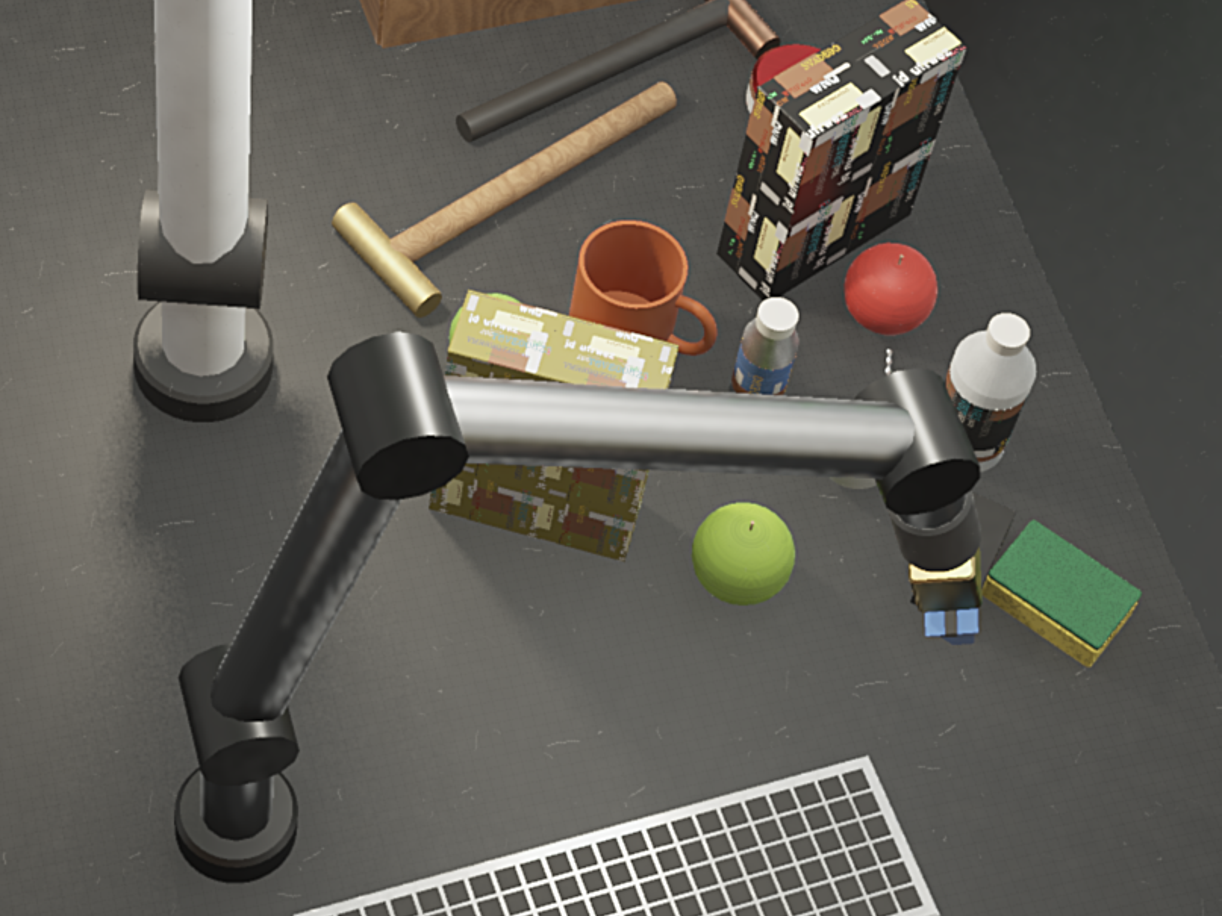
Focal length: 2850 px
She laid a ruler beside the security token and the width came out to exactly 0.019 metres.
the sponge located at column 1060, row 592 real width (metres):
0.1
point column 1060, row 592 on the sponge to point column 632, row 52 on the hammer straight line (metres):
0.6
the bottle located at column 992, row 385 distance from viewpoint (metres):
2.14
